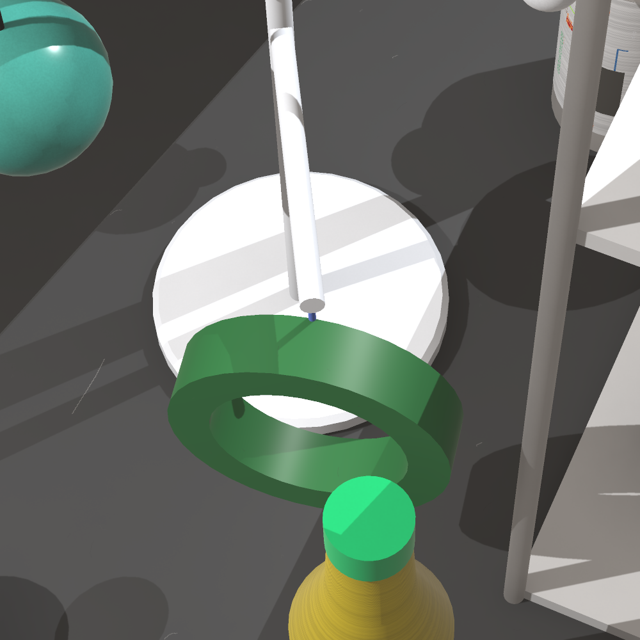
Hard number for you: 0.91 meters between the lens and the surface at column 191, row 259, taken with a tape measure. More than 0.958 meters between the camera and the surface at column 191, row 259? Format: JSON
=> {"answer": false}
